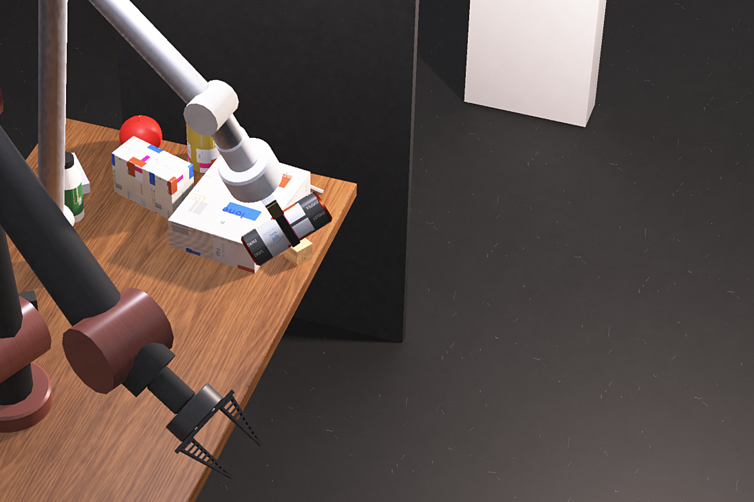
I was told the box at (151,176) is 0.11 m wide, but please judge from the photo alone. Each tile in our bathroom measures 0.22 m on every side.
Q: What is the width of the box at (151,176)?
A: 0.14 m.
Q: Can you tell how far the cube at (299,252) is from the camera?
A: 3.53 m.
